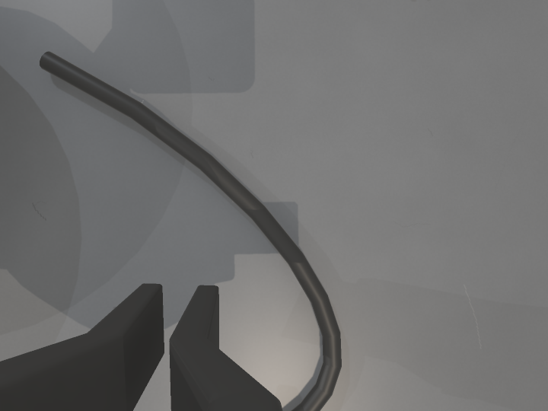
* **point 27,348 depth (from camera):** 0.122 m.
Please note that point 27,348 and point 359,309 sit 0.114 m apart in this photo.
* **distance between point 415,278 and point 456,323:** 0.022 m.
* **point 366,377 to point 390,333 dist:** 0.018 m.
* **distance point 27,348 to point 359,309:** 0.114 m.
